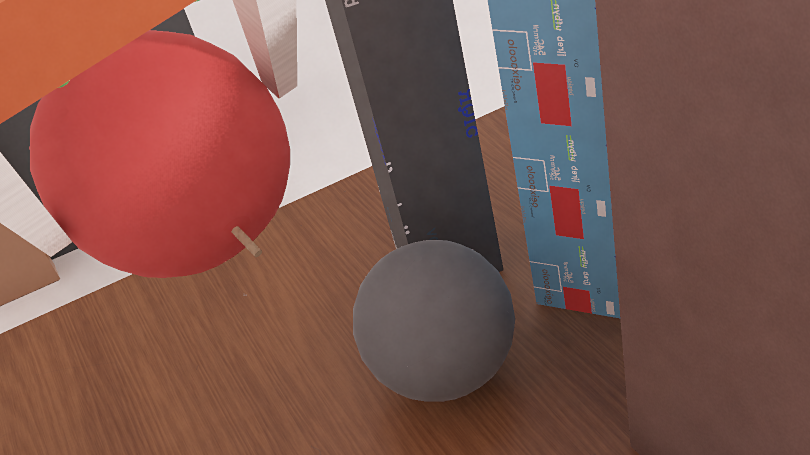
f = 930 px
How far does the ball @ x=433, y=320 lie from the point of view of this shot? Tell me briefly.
Roughly 349 millimeters from the viewpoint.
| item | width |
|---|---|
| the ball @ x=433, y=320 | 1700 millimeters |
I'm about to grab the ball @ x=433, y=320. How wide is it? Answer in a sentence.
That 1700 millimeters doesn't fit this picture. I'd estimate 64 millimeters.
